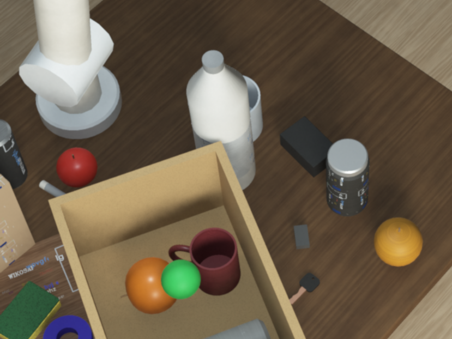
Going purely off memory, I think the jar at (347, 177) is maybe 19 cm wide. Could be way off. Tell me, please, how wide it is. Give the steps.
Distance from the camera: about 200.2 cm
Opposite edges: (326, 177), (368, 177)
Size in the image = 368 - 326 = 42 px
Focal length: about 1330 px
Actual size = distance from the camera * size in the image / focal length = 200.2 * 42 / 1330 = 6.3 cm
